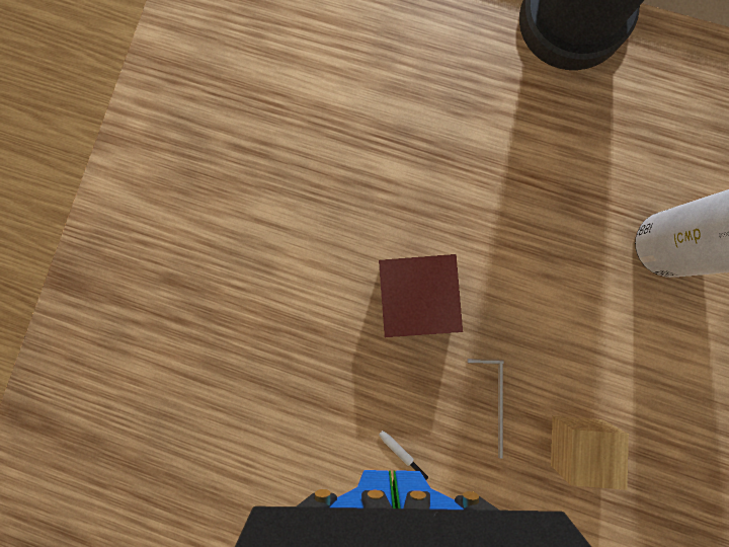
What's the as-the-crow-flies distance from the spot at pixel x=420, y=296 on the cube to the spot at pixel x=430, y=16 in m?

From the spot at pixel x=420, y=296 on the cube to the spot at pixel x=430, y=16 it is 0.246 metres.

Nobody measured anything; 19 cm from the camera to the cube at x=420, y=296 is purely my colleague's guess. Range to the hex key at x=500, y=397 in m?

In camera coordinates, the hex key at x=500, y=397 has a depth of 0.358 metres.

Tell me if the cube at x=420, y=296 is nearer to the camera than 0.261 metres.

Nope.

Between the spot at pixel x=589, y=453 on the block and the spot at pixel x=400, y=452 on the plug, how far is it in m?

Going straight from the spot at pixel x=400, y=452 on the plug to the spot at pixel x=589, y=453 on the block covers 0.137 metres.

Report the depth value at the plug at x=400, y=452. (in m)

Relative to the camera, the plug at x=400, y=452 sits at a depth of 0.356 metres.

